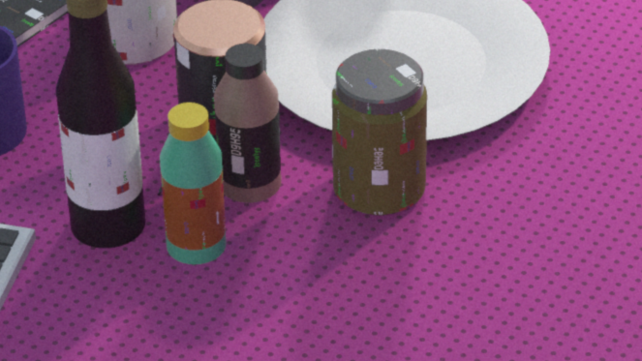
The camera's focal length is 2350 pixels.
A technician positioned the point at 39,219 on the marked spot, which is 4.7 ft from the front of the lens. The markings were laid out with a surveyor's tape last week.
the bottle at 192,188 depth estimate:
4.5 ft
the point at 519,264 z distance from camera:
4.6 ft
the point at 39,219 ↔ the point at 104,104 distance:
0.4 ft
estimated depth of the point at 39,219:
4.7 ft
